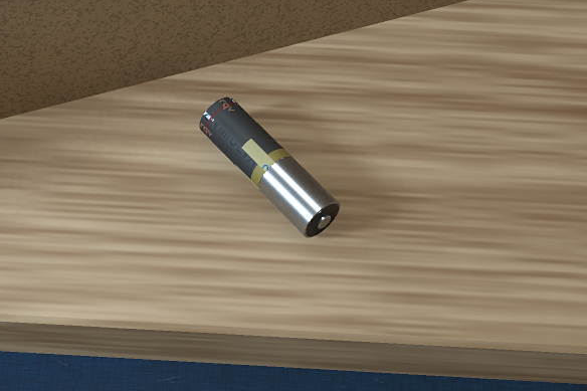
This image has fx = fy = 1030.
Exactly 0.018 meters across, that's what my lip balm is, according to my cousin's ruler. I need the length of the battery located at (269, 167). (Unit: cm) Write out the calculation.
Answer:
Depth ≈ 40.1 cm
Edges: (209, 107), (328, 225)
Size in the image = √((328 - 209)² + (225 - 107)²) = 168 px
Actual size = depth · size in the image / focal length = 40.1 · 168 / 1030 = 6.5 cm
